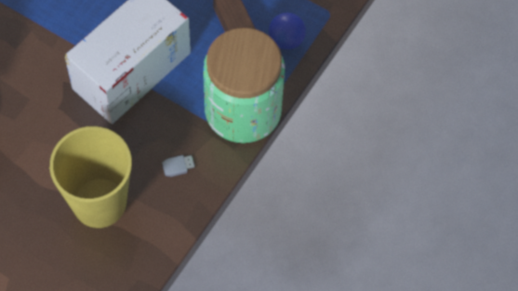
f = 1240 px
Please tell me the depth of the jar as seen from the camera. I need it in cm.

129 centimeters

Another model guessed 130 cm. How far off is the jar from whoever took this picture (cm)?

129 centimeters

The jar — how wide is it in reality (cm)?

8 centimeters

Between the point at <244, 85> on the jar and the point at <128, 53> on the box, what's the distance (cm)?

14 centimeters

